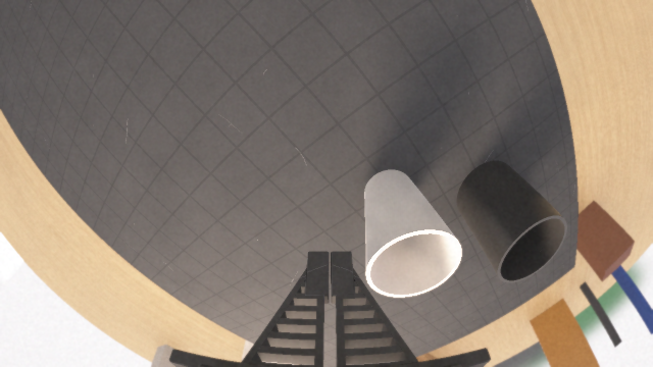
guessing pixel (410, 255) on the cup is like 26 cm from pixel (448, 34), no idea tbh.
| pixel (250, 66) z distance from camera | 19 cm |
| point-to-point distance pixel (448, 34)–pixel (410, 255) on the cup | 18.9 cm |
